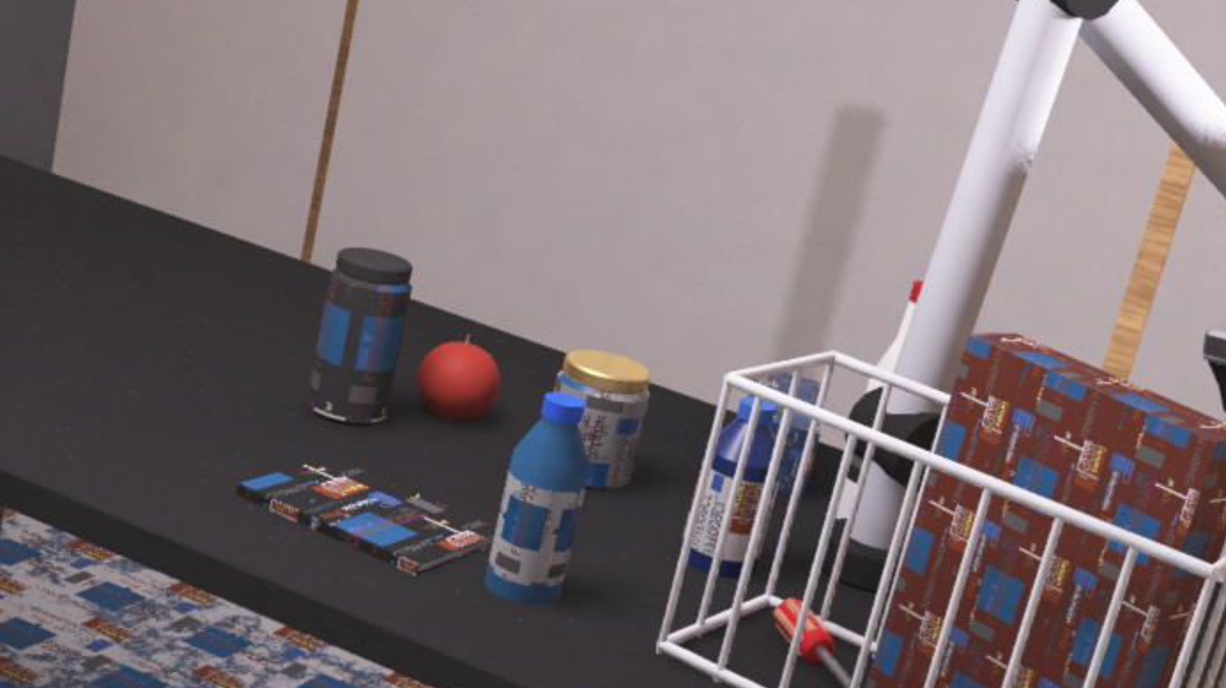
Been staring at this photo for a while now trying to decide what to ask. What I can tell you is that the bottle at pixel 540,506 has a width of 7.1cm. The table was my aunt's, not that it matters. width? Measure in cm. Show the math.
Physical span = 7.1 cm (given)
No estimate is needed, so the answer is 7.1 cm.
